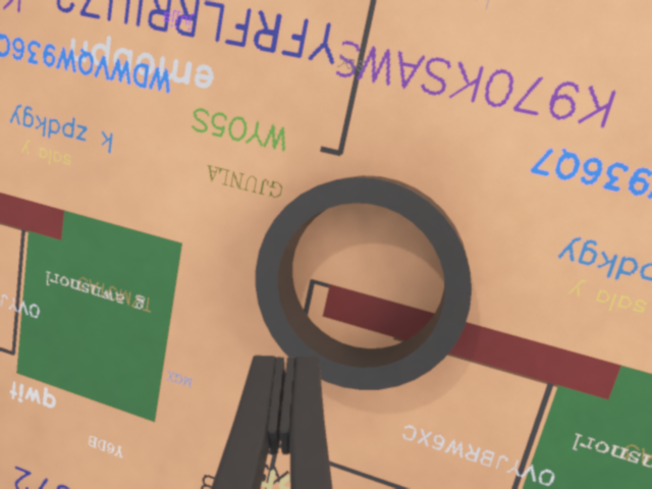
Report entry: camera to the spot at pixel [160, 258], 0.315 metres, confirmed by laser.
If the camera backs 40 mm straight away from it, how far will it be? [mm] That would be 355 mm.
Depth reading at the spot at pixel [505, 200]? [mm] The depth is 262 mm.
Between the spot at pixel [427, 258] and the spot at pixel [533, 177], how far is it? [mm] It comes to 69 mm.
